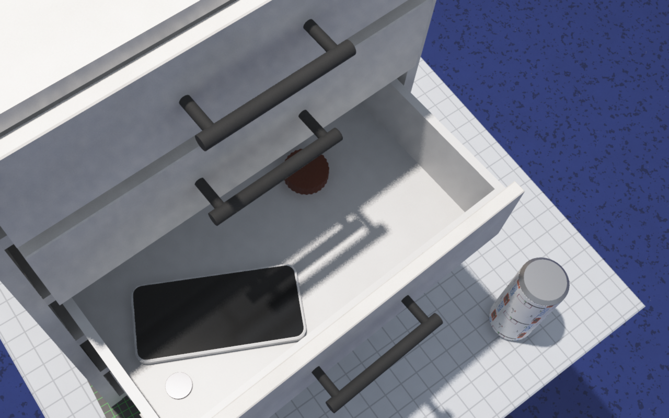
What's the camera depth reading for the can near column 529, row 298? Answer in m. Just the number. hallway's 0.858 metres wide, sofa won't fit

0.811

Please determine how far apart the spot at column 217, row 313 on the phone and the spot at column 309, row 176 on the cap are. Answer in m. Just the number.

0.152

